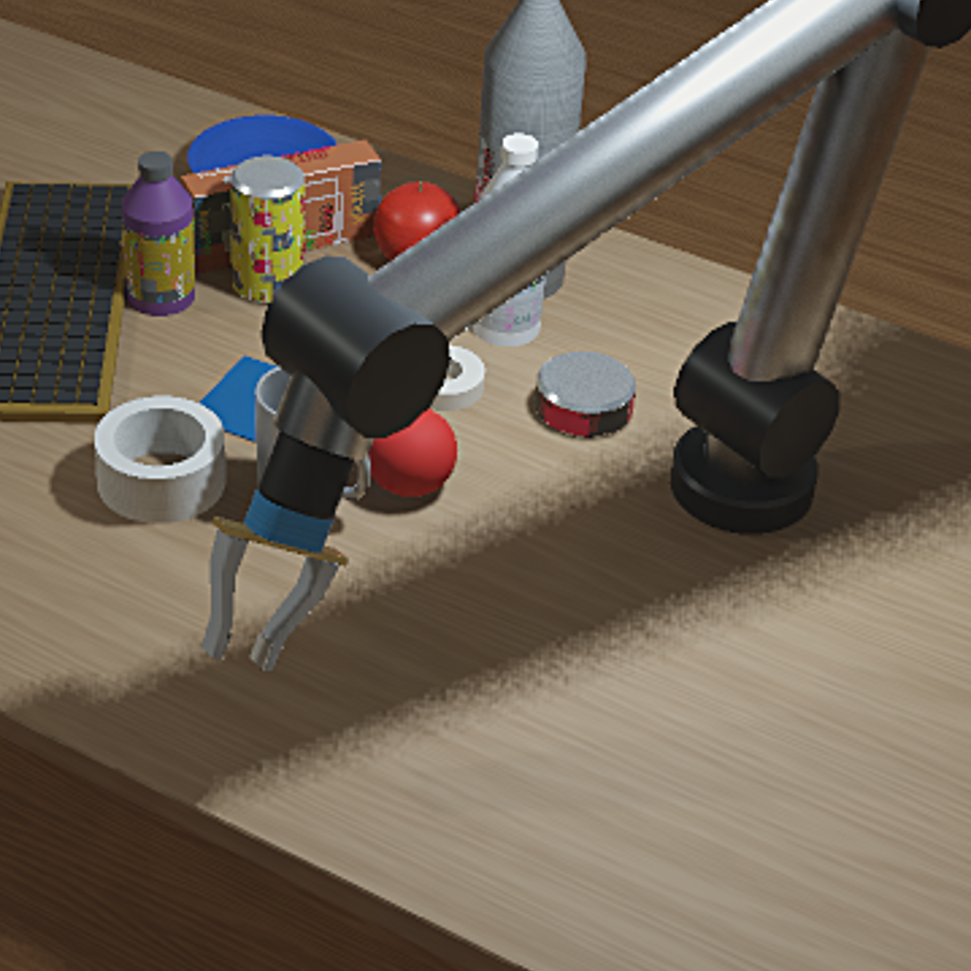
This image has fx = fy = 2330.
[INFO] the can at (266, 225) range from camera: 2.08 m
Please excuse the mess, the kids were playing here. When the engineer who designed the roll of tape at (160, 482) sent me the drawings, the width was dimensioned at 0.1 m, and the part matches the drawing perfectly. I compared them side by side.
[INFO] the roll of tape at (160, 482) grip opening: 0.1 m
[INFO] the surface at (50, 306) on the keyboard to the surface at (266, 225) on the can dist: 0.2 m
